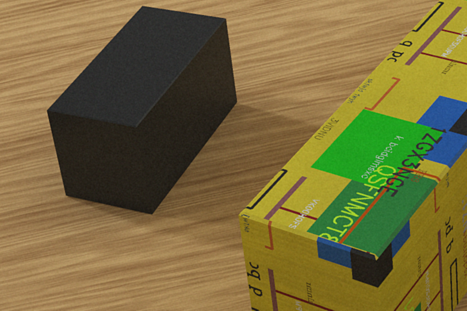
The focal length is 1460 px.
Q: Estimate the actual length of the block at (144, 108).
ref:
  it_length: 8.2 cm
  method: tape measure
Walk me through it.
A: True size ≈ 8.2 cm (as stated)
There's nothing to calculate: the length is 8.2 cm.
